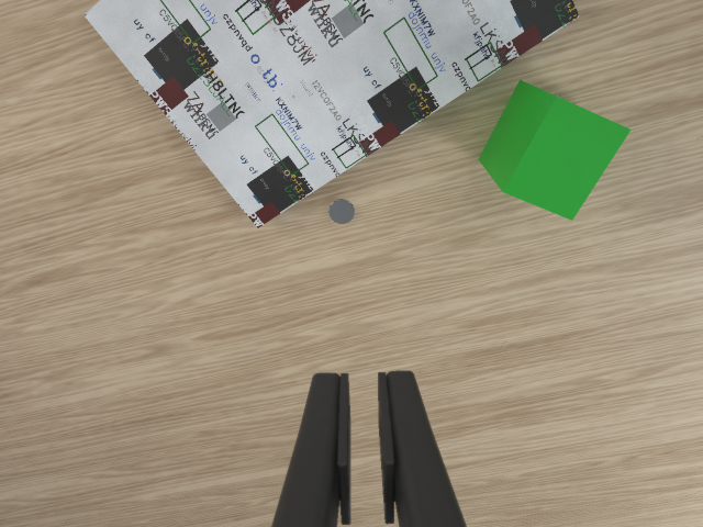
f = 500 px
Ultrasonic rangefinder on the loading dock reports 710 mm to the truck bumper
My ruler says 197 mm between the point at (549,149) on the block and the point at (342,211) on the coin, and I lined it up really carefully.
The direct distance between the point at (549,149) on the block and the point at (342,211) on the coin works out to 197 mm.
